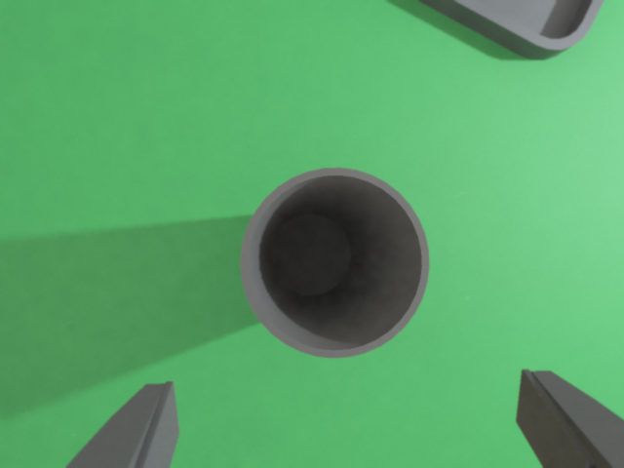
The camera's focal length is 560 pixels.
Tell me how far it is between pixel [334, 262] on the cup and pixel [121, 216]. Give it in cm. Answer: 11.8 cm
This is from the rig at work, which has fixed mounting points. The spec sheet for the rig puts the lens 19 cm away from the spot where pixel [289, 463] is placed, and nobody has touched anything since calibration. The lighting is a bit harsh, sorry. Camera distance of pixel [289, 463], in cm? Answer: 19 cm
